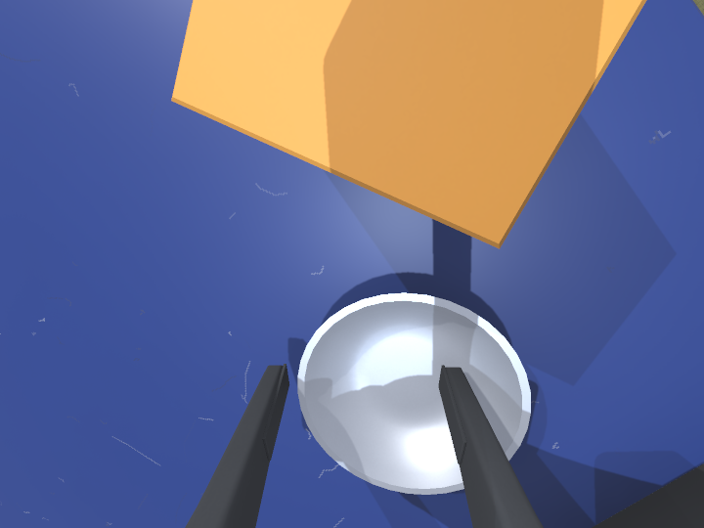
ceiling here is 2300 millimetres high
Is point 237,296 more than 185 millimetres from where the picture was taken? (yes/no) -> No.
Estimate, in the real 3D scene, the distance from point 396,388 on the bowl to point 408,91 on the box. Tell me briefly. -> Straight-line distance, point 396,388 on the bowl to point 408,91 on the box: 130 millimetres.
